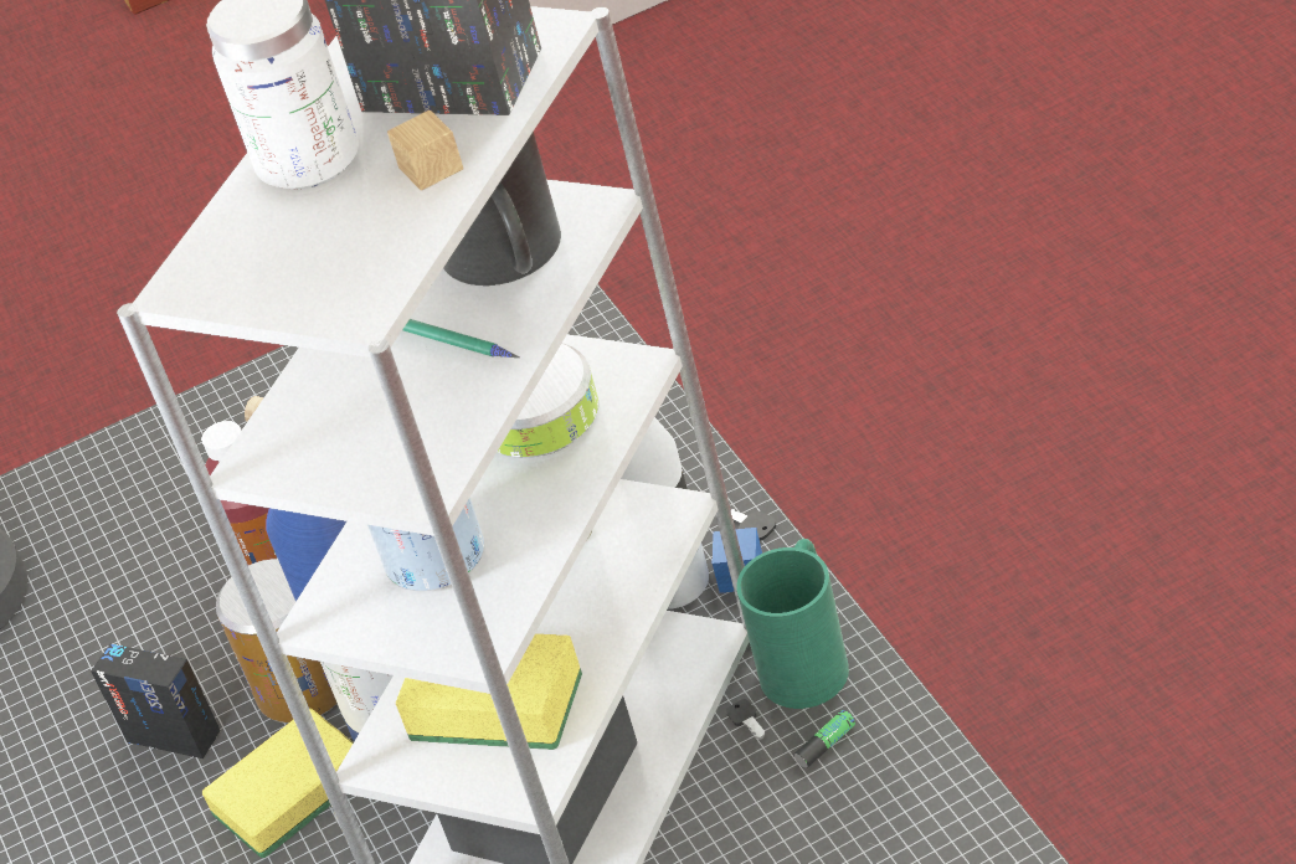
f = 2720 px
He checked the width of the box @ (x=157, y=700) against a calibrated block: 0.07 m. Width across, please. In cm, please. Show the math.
Actual size: about 7.0 cm (as stated)
No estimate is needed, so the answer is 7.0 cm.
